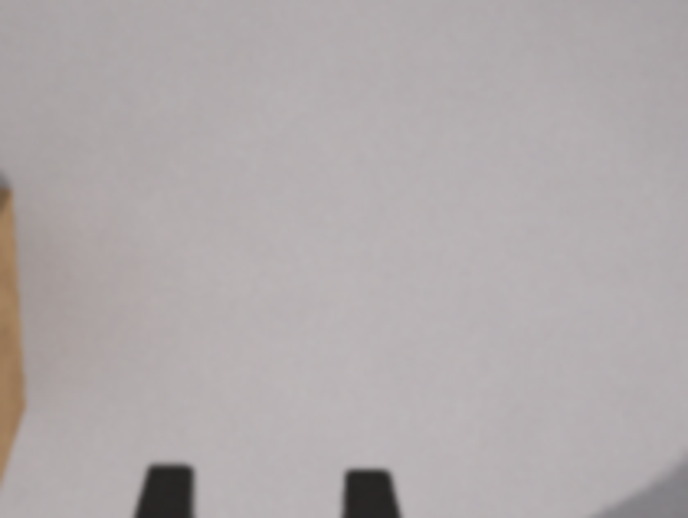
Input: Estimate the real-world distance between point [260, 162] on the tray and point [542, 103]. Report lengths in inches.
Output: Close to 1.6 inches.
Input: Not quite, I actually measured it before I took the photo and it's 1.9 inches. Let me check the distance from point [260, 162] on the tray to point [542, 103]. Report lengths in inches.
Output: I get 1.9 inches.
